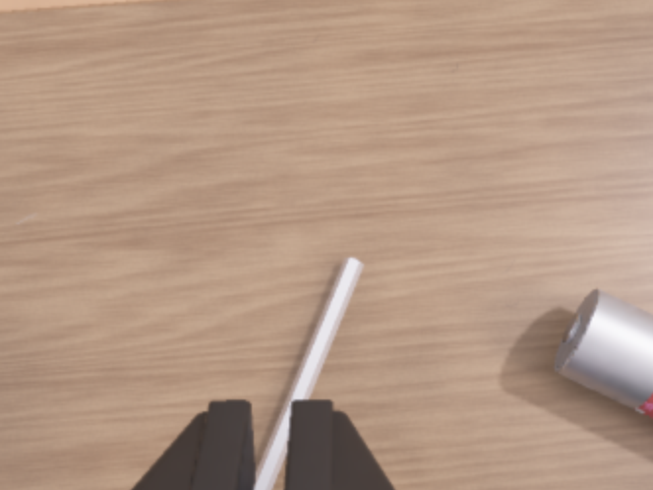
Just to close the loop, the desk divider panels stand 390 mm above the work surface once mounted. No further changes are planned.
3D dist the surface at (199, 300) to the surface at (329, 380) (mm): 36
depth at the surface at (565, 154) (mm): 213
